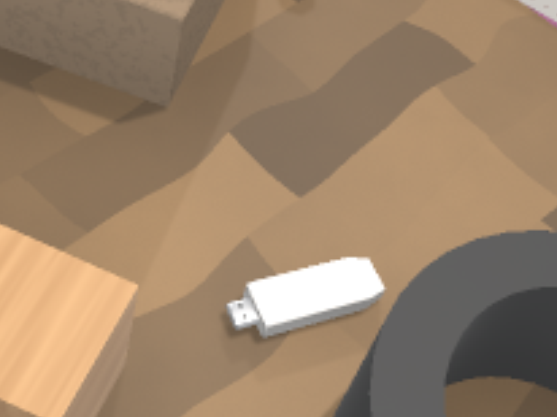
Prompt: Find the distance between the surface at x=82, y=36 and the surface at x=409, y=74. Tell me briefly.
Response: It comes to 0.116 m.

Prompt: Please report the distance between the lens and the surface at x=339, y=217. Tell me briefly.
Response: 0.319 m.

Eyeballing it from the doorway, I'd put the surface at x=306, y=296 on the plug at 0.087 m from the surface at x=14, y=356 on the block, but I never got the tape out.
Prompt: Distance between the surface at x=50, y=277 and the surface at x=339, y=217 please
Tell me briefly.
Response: ~0.107 m

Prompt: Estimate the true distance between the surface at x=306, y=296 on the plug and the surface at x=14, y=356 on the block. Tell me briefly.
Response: Roughly 0.092 m.

